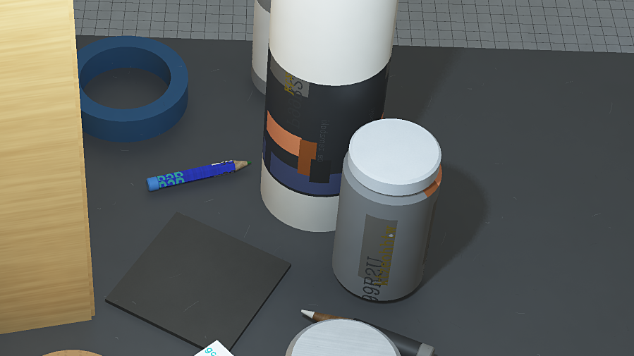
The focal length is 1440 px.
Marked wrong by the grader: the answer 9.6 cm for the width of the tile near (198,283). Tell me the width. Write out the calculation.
Distance from the camera ~ 106.9 cm
Endpoints: (141, 254), (257, 312)
Apparent size = sqrt((257 - 141)**2 + (312 - 254)**2) = 130 px
Physical size = distance from the camera * apparent size / focal length = 106.9 * 130 / 1440 = 9.7 cm
